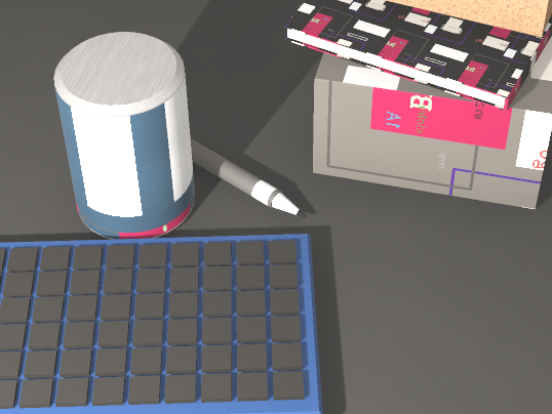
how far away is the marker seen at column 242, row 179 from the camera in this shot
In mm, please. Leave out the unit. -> 740
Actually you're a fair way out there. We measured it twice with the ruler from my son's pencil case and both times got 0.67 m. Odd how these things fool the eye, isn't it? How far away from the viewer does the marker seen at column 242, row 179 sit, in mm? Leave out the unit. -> 670
